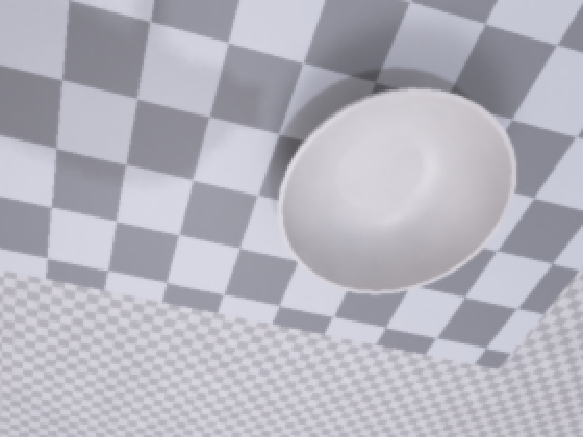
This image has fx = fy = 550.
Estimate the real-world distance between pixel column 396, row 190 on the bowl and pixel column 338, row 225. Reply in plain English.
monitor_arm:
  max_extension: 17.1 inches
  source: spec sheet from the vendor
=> The straight-line distance between pixel column 396, row 190 on the bowl and pixel column 338, row 225 is 1.9 inches.
